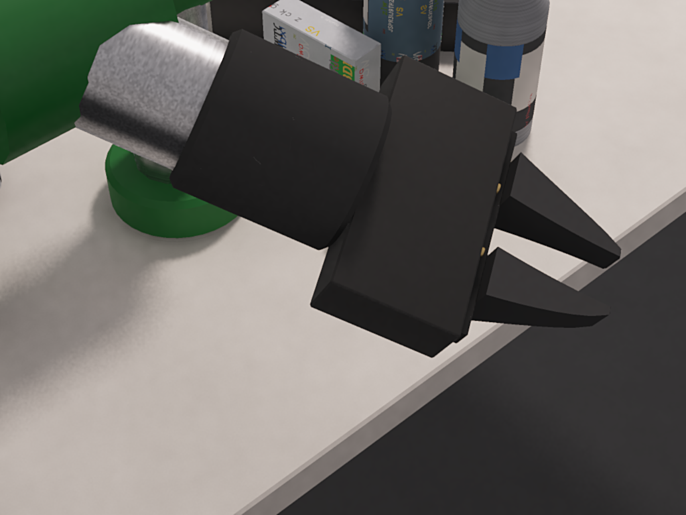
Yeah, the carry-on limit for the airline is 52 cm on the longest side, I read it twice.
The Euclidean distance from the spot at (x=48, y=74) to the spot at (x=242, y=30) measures 8 cm.
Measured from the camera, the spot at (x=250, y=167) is 48 cm away.
